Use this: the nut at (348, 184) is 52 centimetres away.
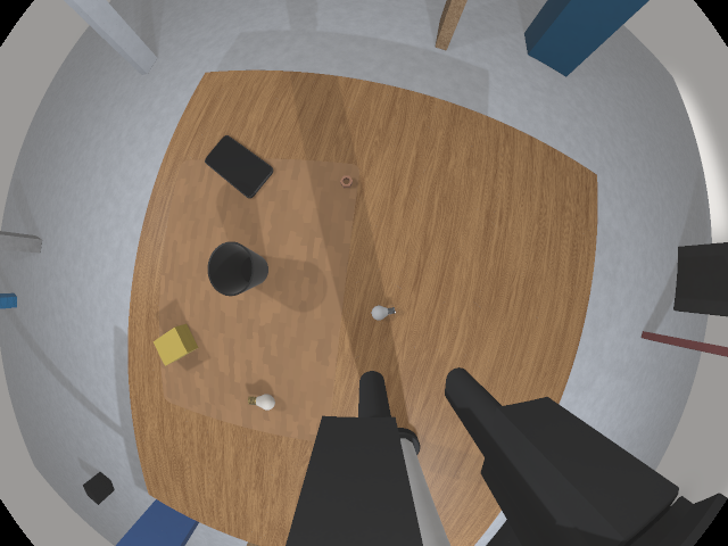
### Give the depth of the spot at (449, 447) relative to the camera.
53.6 centimetres

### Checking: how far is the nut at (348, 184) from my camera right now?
52 centimetres

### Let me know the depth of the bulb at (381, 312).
50.5 centimetres

